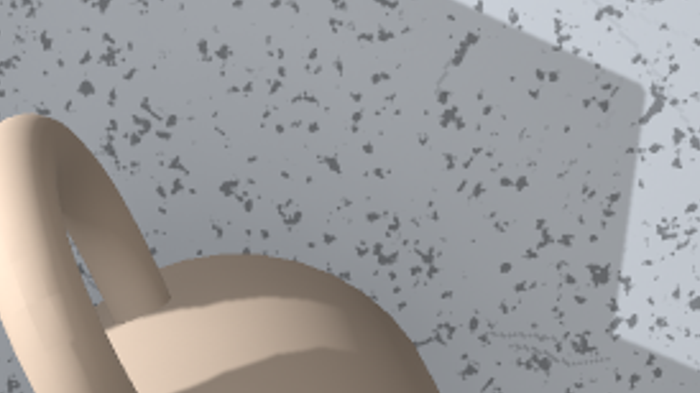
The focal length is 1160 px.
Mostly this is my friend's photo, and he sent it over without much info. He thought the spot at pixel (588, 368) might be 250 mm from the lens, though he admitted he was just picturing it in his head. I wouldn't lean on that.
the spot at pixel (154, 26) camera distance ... 195 mm
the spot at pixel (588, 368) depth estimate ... 215 mm
